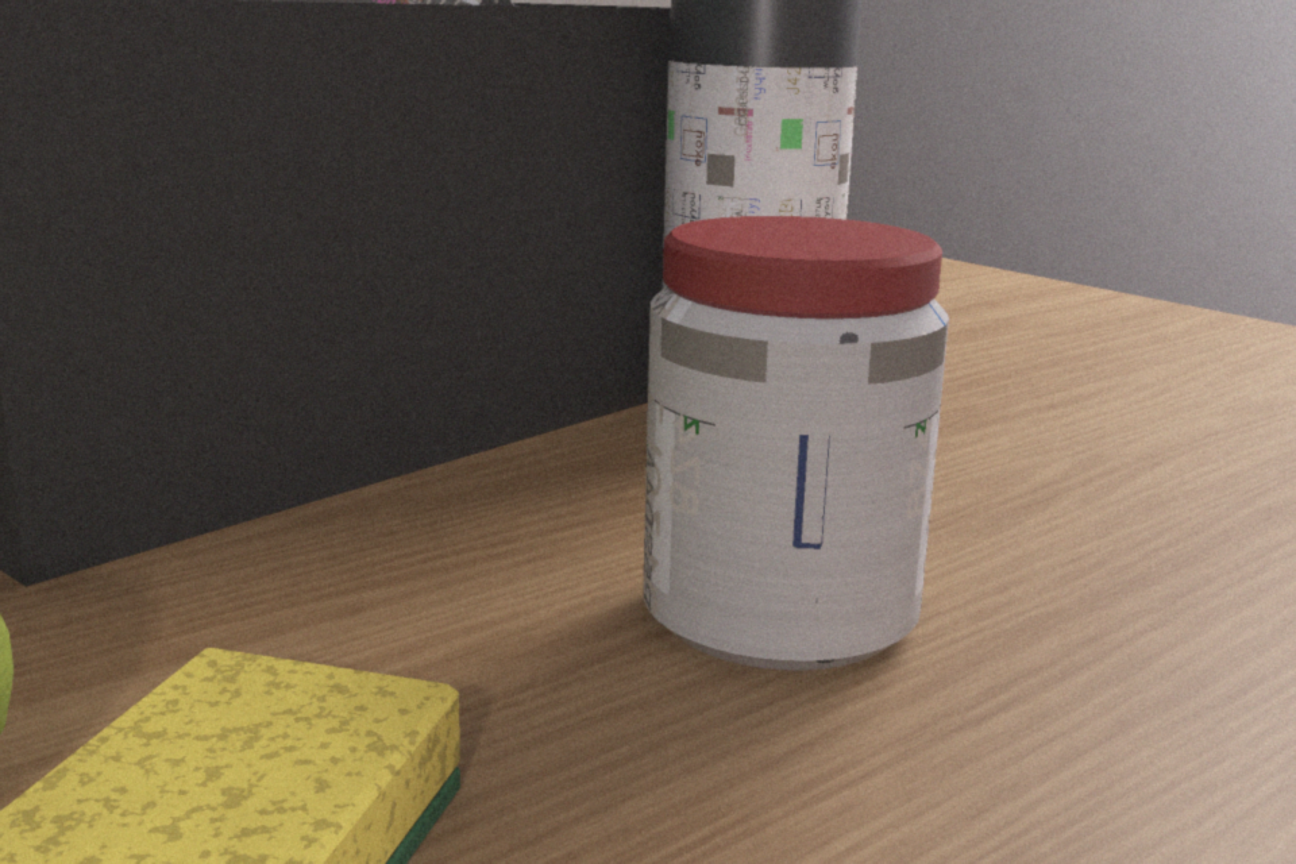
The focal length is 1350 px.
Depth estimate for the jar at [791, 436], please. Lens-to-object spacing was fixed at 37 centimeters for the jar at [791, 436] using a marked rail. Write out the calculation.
Distance ≈ 37.0 cm (given)
No estimate is needed, so the answer is 37.0 cm.
